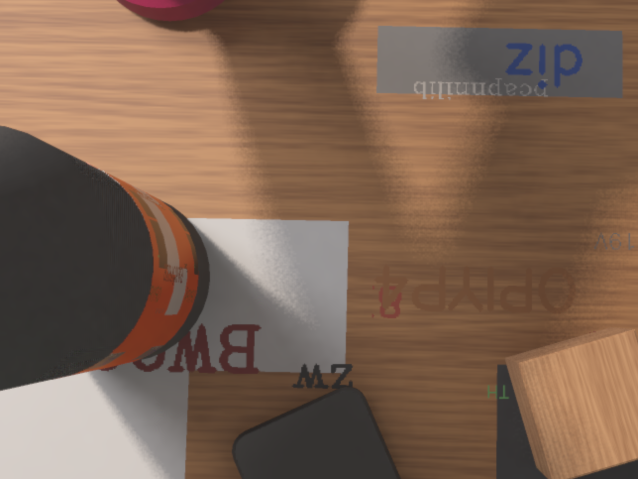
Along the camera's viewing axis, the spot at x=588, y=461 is 53.8 centimetres out.
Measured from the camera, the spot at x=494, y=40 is 61 centimetres away.
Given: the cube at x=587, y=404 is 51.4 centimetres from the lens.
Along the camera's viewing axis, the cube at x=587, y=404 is 51.4 centimetres out.
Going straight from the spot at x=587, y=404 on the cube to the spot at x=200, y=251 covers 19.6 centimetres.
